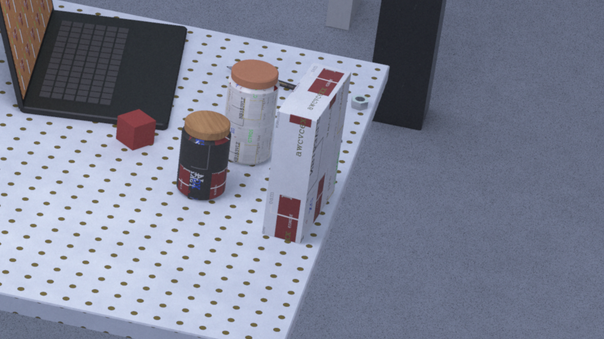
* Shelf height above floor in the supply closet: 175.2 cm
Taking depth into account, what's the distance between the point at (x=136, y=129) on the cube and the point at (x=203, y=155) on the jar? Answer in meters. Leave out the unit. 0.17
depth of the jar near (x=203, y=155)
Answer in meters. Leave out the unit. 3.37
